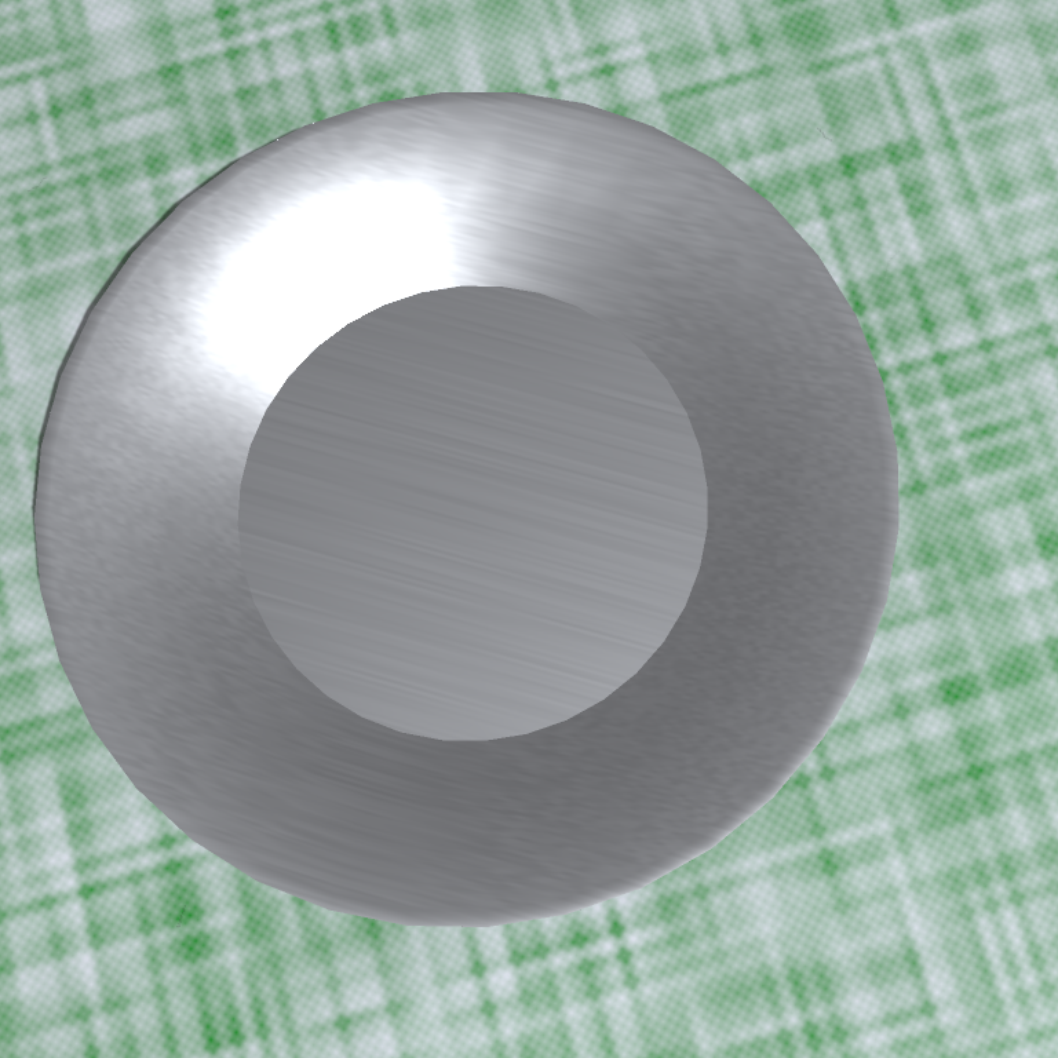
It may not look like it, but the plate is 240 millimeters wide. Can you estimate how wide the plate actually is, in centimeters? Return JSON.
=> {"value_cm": 24}
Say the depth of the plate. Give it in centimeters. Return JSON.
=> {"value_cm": 54.4}
